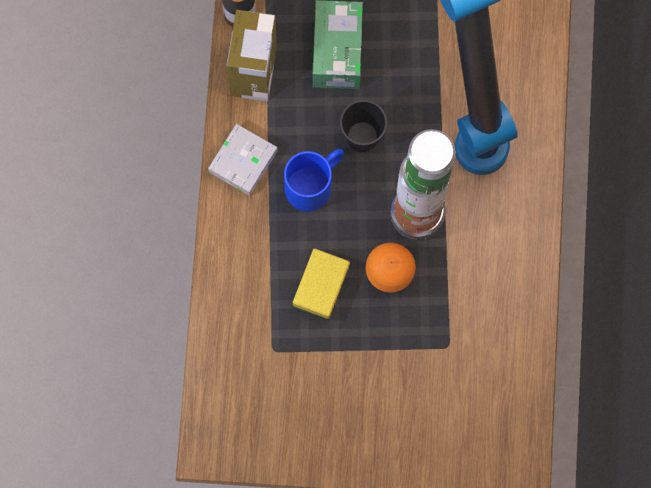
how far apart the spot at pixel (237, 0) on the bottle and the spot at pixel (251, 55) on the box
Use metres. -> 0.12 metres.
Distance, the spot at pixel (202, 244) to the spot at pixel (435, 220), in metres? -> 0.37 metres.
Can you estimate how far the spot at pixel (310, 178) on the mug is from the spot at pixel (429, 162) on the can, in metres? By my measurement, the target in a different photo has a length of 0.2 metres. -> 0.42 metres.
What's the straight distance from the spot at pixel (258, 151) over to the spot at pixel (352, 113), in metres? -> 0.16 metres.
